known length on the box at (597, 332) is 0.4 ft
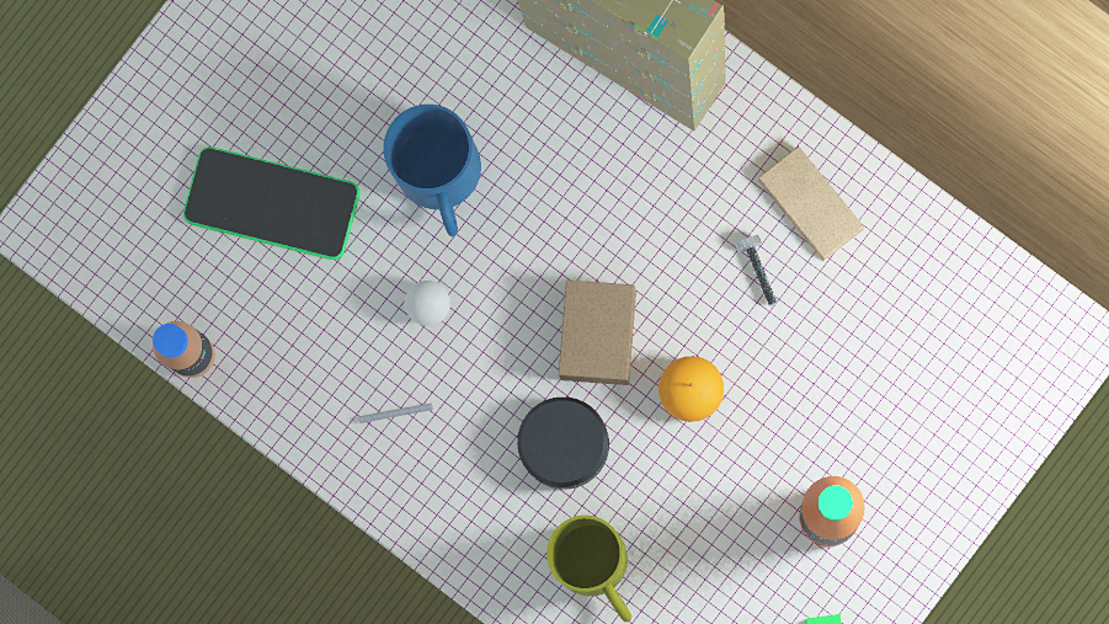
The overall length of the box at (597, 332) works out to 0.4 ft.
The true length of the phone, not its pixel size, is 0.7 ft.
